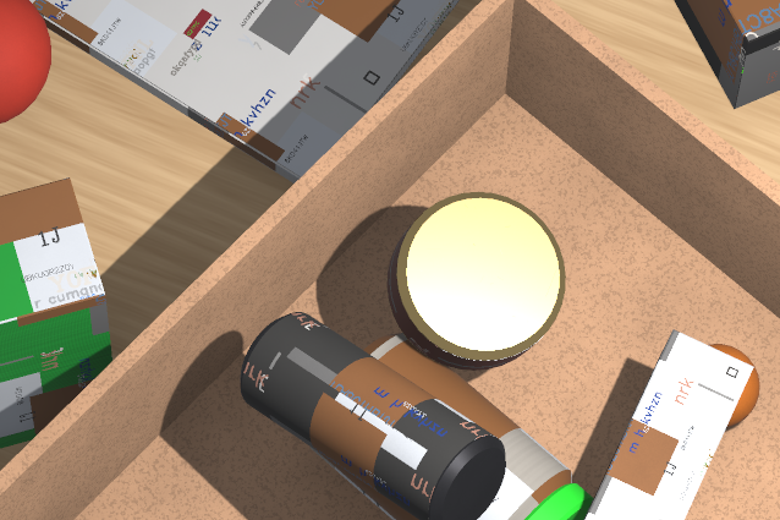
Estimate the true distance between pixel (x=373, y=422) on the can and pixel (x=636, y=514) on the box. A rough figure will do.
Taking depth into account, pixel (x=373, y=422) on the can and pixel (x=636, y=514) on the box are 14 cm apart.
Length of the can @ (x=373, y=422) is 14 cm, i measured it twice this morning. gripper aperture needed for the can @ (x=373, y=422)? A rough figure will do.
Width-wise, the can @ (x=373, y=422) comes in at 5 cm.
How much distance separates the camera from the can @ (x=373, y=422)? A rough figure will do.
The distance between the lens and the can @ (x=373, y=422) is 205 cm.
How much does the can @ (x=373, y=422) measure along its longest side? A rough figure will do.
The true length of the can @ (x=373, y=422), not its pixel size, is 14 cm.
